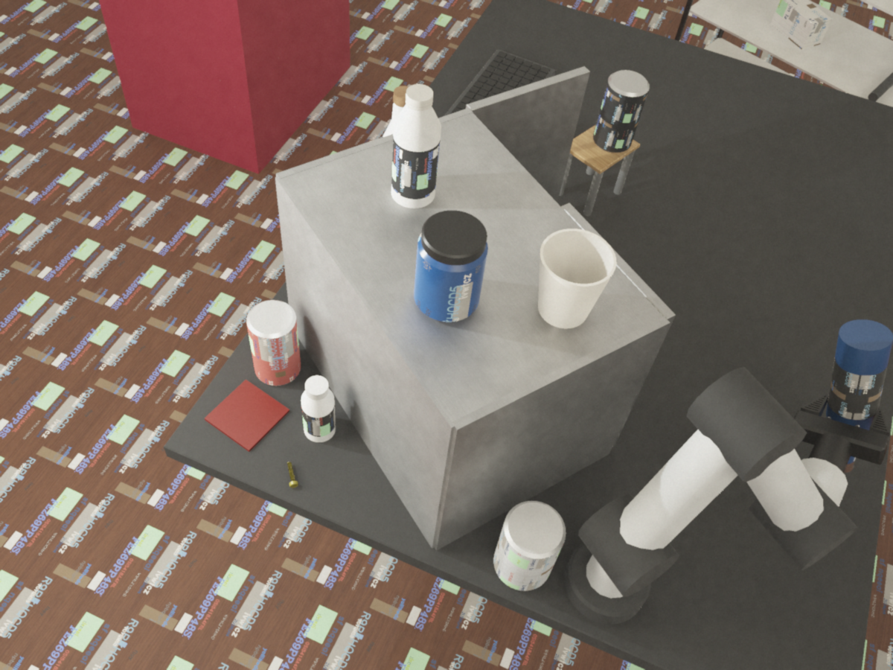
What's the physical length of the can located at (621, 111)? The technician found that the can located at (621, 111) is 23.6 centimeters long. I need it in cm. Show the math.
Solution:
Real span ≈ 23.6 cm (from the question)
There's nothing to calculate: the length is 23.6 cm.
